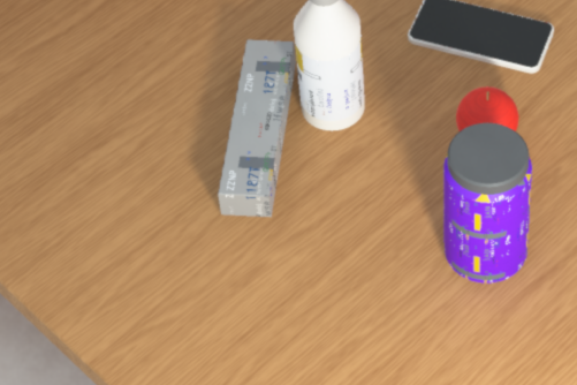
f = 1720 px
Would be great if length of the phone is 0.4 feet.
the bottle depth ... 5.4 feet
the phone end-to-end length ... 0.5 feet
